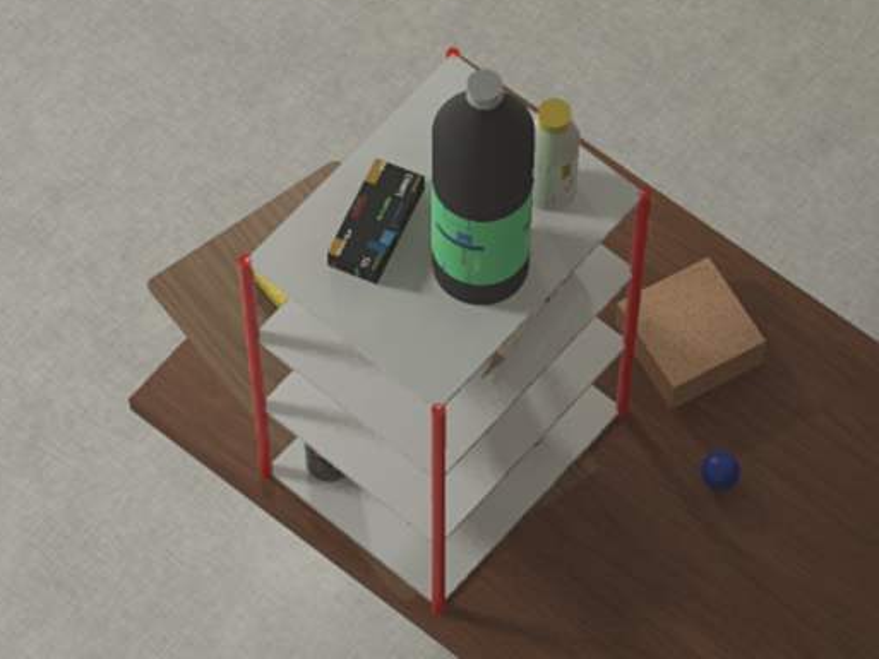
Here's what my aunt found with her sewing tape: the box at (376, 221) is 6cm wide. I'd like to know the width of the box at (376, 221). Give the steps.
True size ≈ 6.0 cm (your figure)
Answer: 6.0 cm
